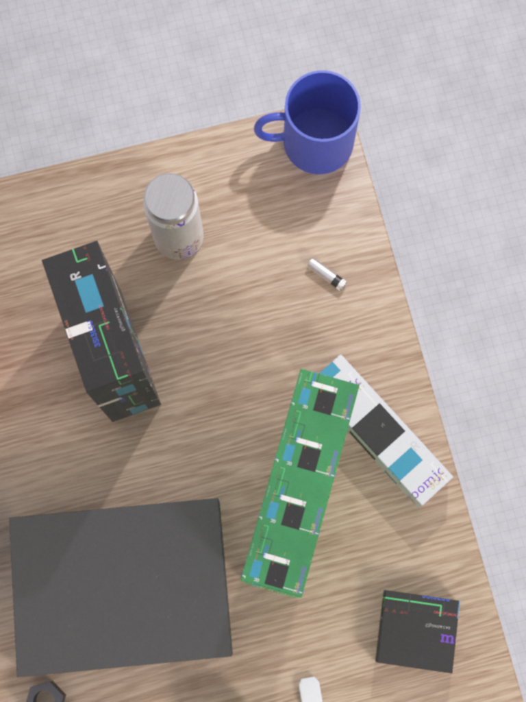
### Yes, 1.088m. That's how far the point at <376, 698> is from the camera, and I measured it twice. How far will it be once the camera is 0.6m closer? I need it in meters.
0.488

